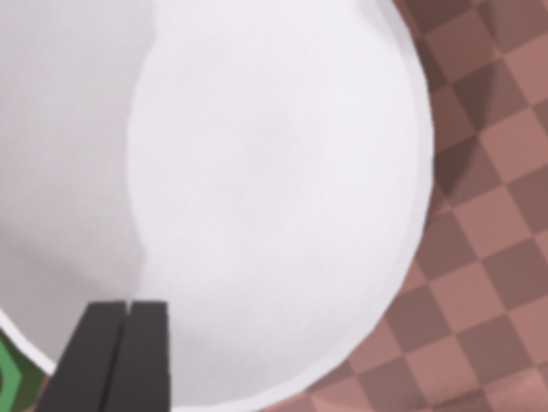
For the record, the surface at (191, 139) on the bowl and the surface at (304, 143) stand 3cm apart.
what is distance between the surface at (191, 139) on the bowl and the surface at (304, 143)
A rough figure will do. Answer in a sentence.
As the crow flies, the surface at (191, 139) on the bowl to the surface at (304, 143) is 3cm.

